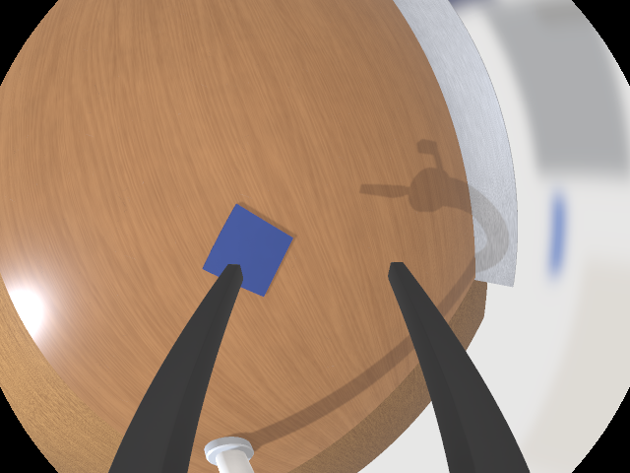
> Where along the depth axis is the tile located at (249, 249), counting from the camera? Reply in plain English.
24.5 cm or so.
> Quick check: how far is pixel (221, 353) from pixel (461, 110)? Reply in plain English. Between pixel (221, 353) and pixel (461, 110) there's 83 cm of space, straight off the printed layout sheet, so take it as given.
Using the given value, 83 cm.
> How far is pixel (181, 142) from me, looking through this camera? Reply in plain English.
That's 19.6 cm.
